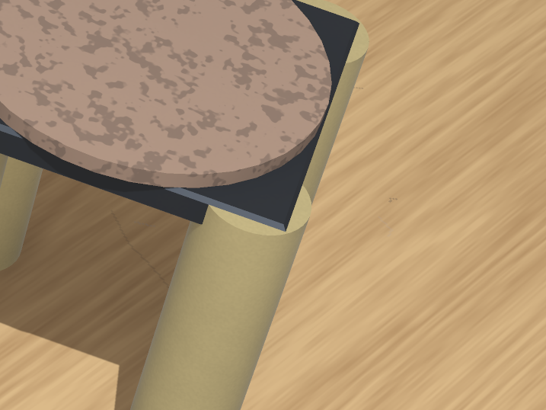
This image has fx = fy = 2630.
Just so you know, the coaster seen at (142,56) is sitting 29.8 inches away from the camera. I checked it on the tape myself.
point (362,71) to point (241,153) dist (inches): 10.8
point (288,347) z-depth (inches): 34.8
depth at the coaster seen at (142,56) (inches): 29.8
